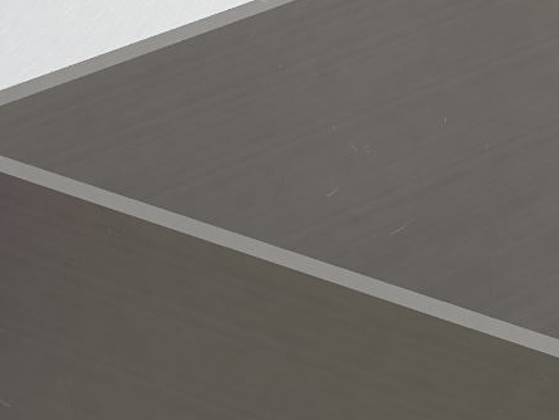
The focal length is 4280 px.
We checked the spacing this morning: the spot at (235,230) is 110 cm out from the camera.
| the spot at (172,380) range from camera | 95.8 cm |
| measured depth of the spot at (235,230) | 110 cm |
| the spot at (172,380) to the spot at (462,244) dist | 23.7 cm |
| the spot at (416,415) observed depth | 91.2 cm |
